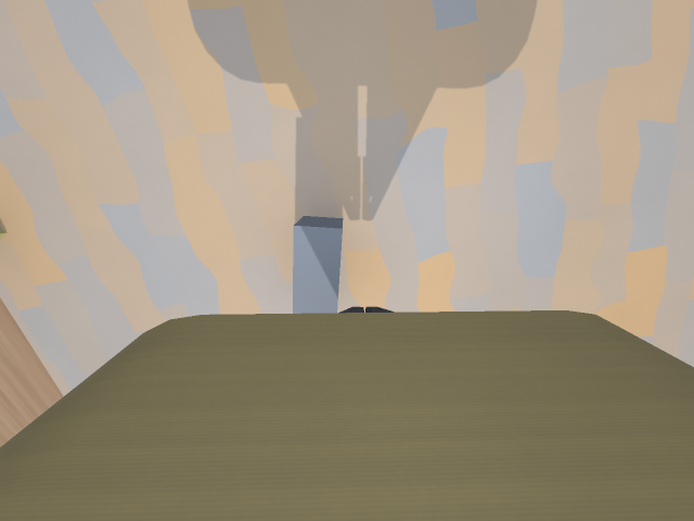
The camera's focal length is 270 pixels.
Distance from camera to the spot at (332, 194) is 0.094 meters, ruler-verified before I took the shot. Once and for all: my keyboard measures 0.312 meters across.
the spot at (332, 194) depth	0.094 meters
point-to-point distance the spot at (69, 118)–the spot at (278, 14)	0.073 meters
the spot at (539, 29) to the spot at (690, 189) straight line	0.078 meters
